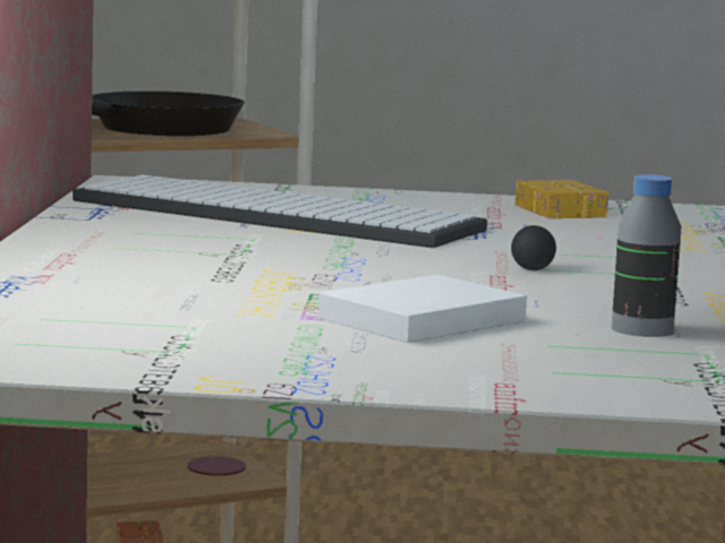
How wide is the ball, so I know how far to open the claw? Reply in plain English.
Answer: The width of the ball is 0.04 meters.
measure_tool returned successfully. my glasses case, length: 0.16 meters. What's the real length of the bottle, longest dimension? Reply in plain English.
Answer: Along its longest axis, the bottle measures 0.13 meters.
